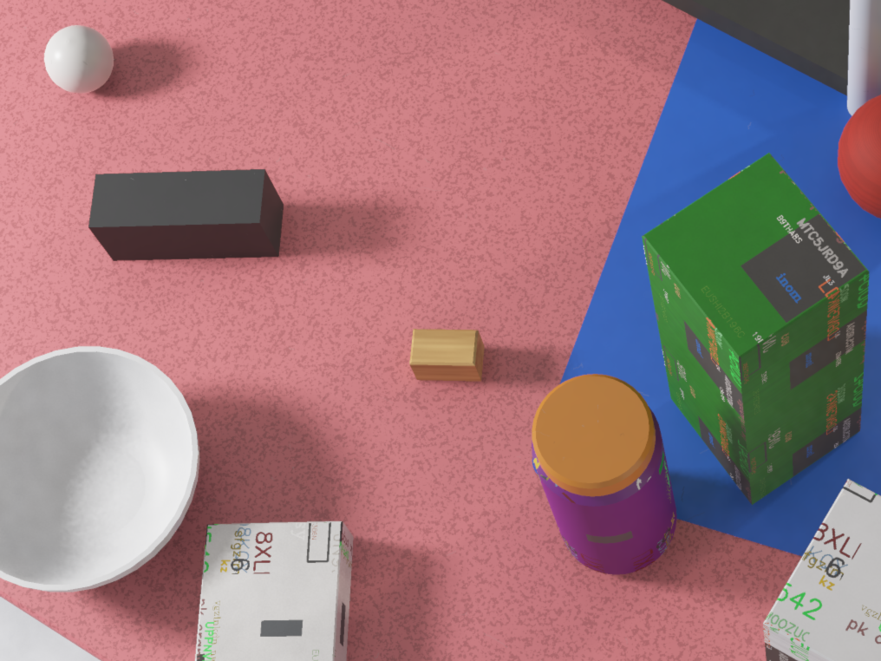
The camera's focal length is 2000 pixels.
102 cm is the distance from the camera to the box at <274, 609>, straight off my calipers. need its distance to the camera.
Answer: 102 cm.
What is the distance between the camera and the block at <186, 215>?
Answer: 110 cm.
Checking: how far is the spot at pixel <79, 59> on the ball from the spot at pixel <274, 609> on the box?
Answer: 36 cm.
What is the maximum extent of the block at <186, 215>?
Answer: 11 cm.
